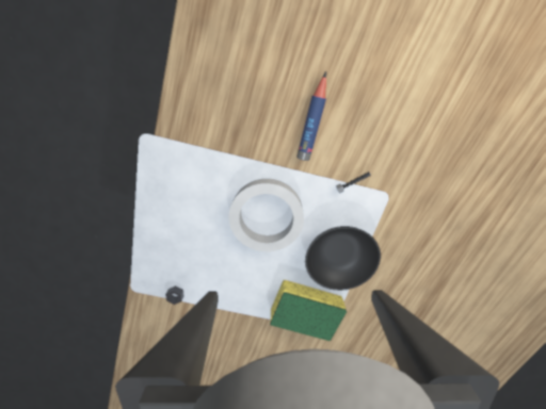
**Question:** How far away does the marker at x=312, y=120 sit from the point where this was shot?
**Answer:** About 34.1cm.

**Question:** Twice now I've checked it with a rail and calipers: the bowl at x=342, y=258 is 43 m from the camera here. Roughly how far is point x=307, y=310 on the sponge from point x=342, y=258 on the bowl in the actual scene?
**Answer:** About 9.8cm.

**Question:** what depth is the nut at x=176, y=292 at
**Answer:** About 45.1cm.

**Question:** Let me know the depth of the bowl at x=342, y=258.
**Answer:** 43 m can't be right. It looks like about 43cm.

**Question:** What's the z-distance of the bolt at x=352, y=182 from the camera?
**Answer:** About 37.8cm.

